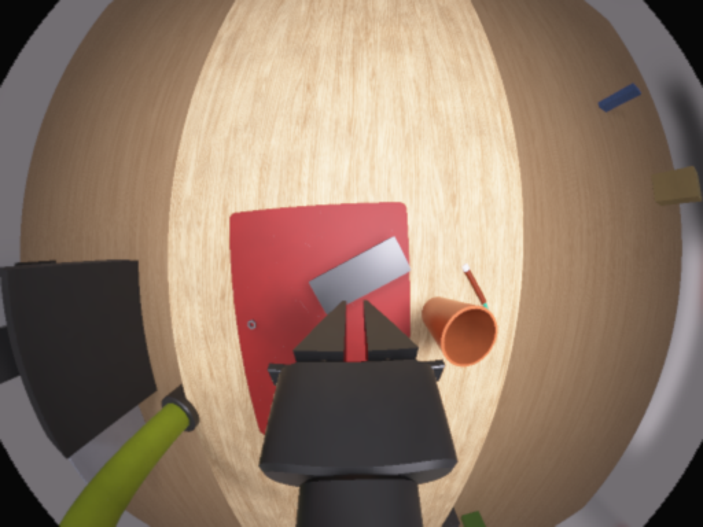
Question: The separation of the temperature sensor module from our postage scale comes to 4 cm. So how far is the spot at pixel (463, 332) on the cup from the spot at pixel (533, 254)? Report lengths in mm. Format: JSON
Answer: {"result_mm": 1041}

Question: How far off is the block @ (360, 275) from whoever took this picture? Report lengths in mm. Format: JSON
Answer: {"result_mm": 300}

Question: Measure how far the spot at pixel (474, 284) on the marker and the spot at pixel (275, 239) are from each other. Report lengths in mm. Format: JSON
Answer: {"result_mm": 302}

